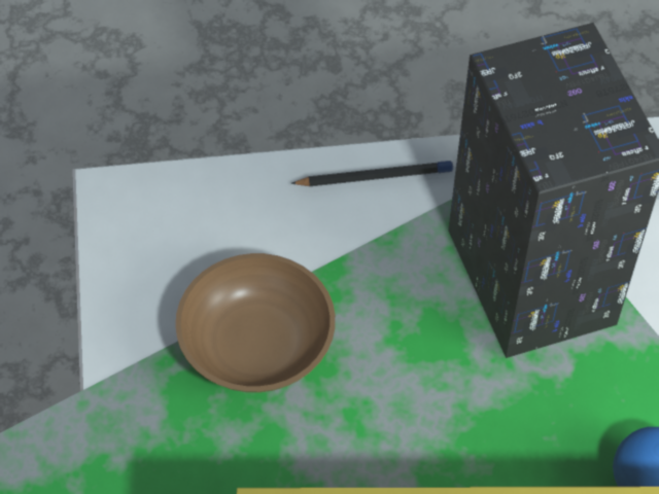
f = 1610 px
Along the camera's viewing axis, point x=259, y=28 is 1870 mm out.
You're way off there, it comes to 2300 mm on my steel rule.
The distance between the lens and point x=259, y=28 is 2300 mm.
